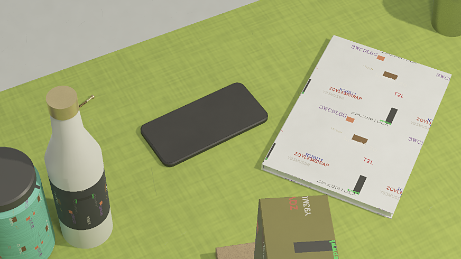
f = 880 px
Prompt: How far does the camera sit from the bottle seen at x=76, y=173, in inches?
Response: approximately 35.6 inches

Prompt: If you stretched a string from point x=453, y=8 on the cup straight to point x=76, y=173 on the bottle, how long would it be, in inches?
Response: approximately 22.9 inches

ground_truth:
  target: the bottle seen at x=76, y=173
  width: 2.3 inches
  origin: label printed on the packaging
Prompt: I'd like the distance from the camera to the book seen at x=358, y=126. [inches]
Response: approximately 44.7 inches

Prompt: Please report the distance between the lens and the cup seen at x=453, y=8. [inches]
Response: approximately 47.2 inches

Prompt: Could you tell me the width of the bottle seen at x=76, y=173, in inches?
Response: 2.3 inches

